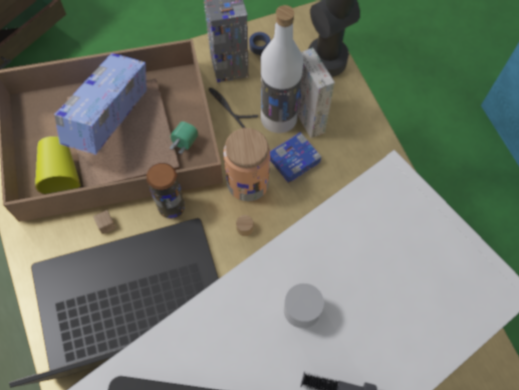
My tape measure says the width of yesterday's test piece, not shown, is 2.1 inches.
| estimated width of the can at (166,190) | 1.9 inches |
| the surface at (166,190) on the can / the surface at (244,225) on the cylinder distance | 6.6 inches |
